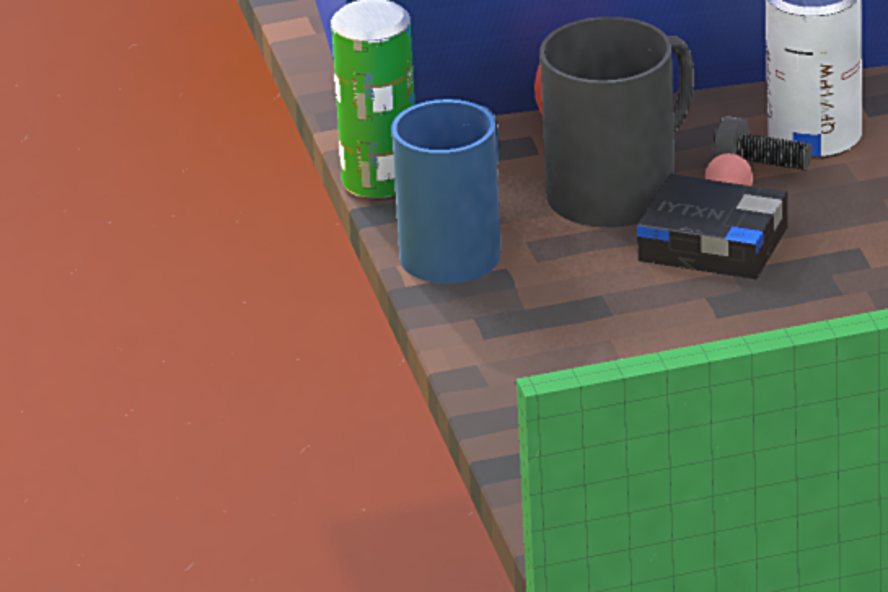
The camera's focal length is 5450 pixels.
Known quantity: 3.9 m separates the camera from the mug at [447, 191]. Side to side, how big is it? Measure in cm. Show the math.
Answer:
Distance from the camera = 390.0 cm (as stated)
Opposite edges: (396, 193), (497, 190)
Size in the image = sqrt((497 - 396)**2 + (193 - 190)**2) = 101 px
Physical size = distance from the camera * size in the image / focal length = 390.0 * 101 / 5450 = 7.2 cm
